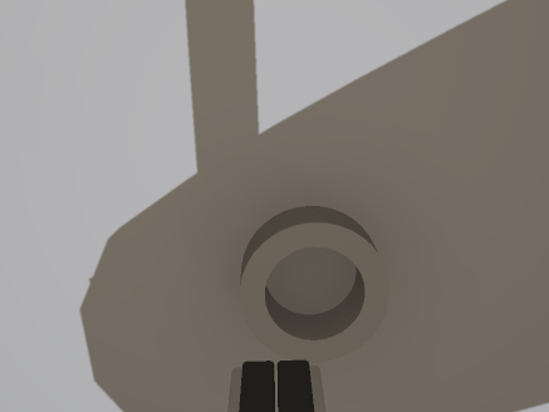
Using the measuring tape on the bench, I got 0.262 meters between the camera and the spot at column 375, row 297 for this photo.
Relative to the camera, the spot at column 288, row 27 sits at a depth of 0.256 meters.
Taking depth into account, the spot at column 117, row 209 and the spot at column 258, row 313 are 0.077 meters apart.
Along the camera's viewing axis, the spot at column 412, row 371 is 0.3 meters out.
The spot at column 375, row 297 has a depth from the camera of 0.262 meters.
